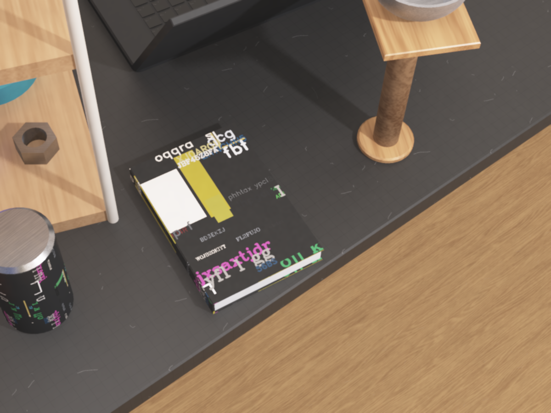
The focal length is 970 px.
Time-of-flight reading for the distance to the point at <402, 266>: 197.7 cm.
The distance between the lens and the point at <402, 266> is 197.7 cm.
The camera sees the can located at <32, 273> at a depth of 81.1 cm.
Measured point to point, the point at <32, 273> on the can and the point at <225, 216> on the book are 21.7 cm apart.
